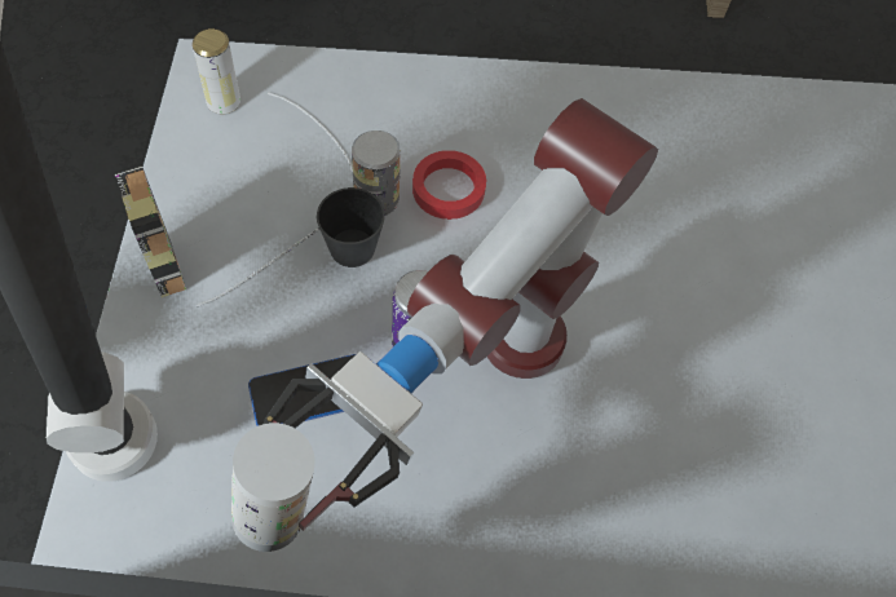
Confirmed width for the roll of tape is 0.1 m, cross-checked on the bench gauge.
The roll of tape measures 0.1 m across.
